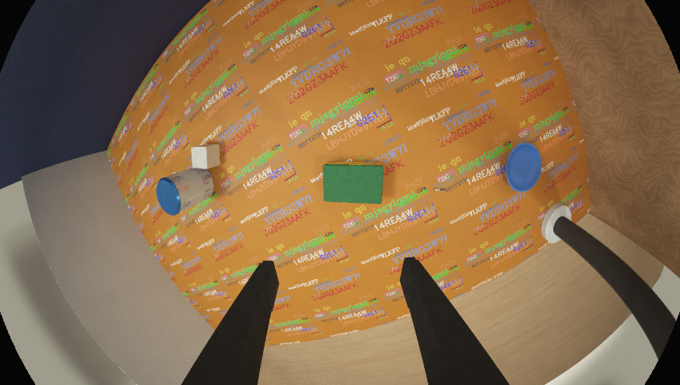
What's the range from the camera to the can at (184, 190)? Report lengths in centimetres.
Along the camera's viewing axis, the can at (184, 190) is 33.4 cm out.

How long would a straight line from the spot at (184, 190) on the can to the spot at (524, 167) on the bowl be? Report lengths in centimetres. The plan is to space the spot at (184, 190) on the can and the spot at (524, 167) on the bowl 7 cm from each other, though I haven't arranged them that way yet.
A straight line from the spot at (184, 190) on the can to the spot at (524, 167) on the bowl would be 62.4 cm long.

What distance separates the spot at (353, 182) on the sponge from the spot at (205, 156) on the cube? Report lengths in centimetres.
From the spot at (353, 182) on the sponge to the spot at (205, 156) on the cube it is 27.6 cm.

